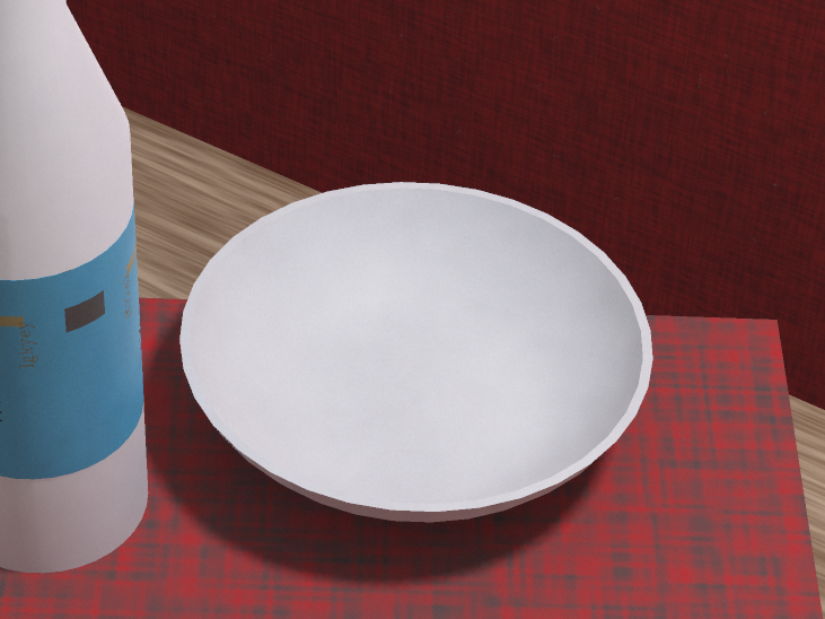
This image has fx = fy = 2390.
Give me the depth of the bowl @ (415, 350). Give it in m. About 0.759 m.
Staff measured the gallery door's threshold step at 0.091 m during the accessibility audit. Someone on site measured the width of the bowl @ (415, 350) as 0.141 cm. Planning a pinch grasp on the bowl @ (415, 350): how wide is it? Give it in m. About 0.141 m, going by the photo. Is 0.141 cm a typo?
